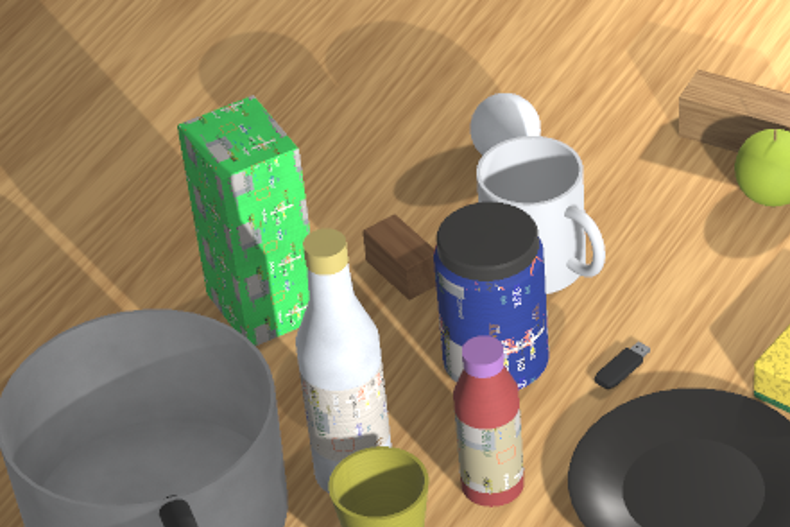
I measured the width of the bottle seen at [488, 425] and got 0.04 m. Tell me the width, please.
0.04 m
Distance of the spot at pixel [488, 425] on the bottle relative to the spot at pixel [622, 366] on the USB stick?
0.16 m
